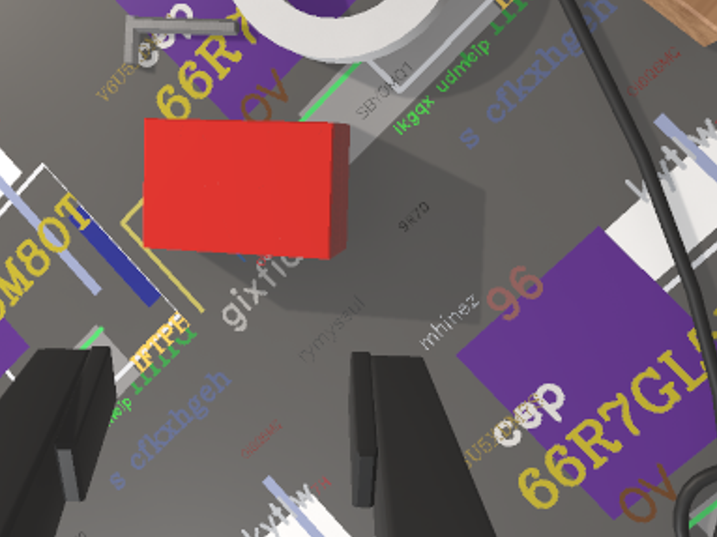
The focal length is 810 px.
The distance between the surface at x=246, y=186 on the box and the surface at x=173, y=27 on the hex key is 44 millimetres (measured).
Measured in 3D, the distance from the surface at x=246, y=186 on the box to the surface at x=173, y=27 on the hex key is 44 millimetres.
